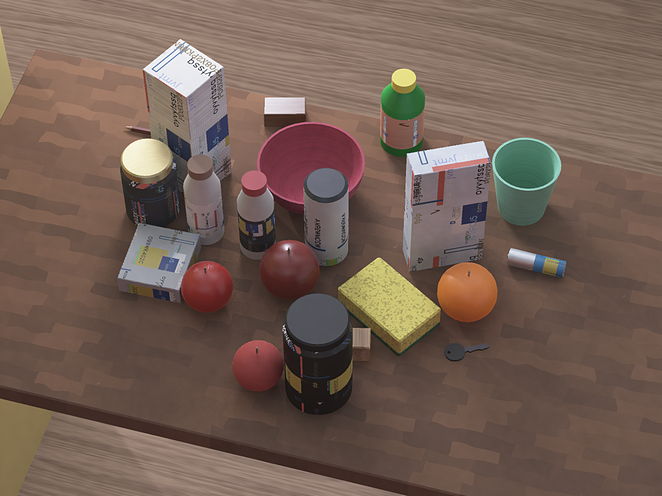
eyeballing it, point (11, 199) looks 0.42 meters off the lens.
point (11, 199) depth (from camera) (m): 2.31
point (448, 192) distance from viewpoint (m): 2.13
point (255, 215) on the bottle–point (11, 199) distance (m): 0.34
